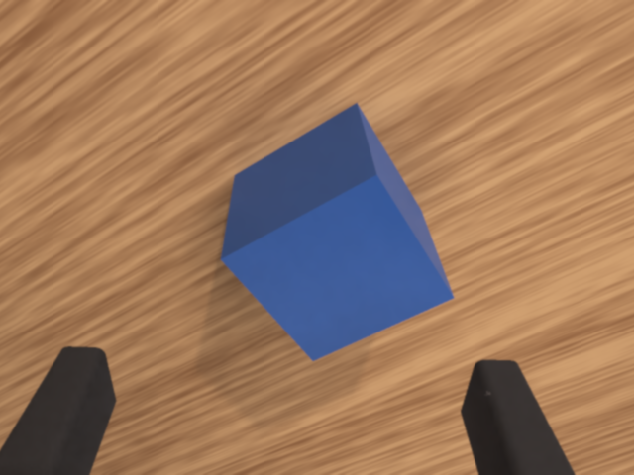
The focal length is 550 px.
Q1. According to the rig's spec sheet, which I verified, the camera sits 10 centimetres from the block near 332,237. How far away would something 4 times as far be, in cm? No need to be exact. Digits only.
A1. 40

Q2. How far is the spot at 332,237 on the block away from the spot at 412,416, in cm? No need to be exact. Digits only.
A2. 11

